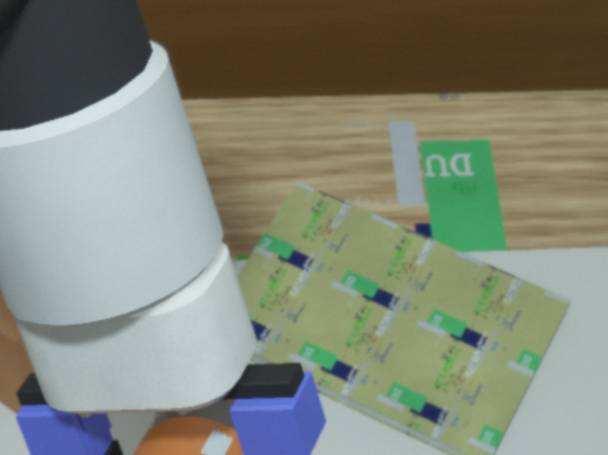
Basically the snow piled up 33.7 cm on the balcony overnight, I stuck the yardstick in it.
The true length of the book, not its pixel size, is 17.2 cm.
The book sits 99.9 cm from the camera.
